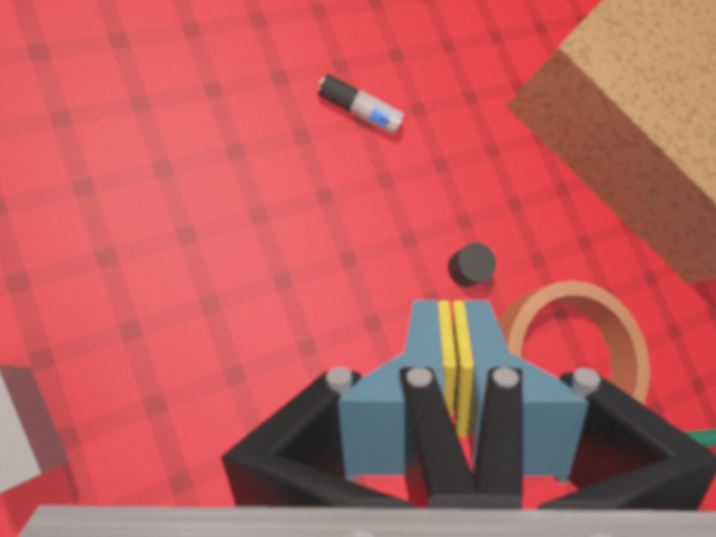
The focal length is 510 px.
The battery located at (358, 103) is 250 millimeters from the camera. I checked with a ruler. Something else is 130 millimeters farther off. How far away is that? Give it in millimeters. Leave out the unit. 380
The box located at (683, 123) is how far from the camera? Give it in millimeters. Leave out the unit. 234
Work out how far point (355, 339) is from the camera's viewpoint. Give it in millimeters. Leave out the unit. 236
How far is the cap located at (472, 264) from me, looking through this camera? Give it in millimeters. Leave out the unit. 238
